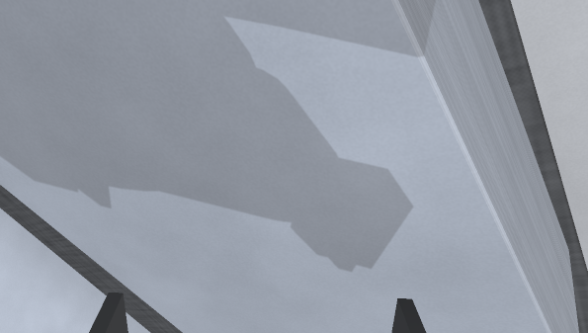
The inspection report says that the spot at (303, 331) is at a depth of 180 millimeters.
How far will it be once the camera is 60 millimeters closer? That would be 120 millimeters.
